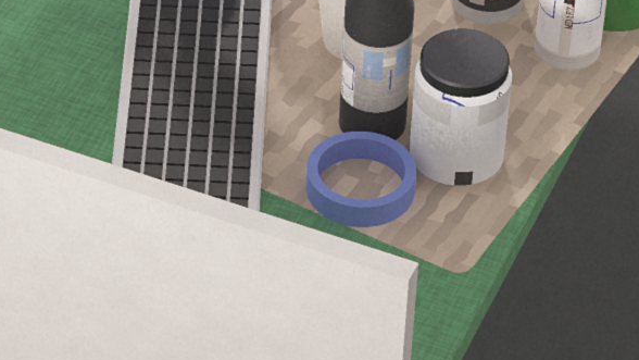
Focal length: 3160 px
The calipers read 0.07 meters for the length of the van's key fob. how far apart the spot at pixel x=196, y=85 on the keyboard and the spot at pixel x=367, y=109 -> The Euclidean distance from the spot at pixel x=196, y=85 on the keyboard to the spot at pixel x=367, y=109 measures 0.16 meters.
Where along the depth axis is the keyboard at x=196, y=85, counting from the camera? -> The z-distance from the camera to the keyboard at x=196, y=85 is 2.81 meters.
